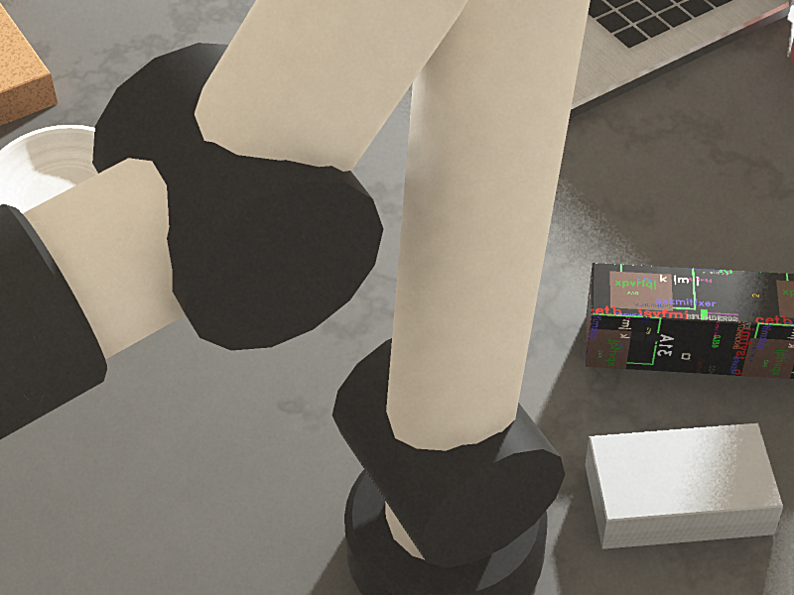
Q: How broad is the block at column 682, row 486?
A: 0.057 m.
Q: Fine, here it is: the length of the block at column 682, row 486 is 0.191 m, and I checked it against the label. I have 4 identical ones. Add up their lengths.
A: 0.764 m.
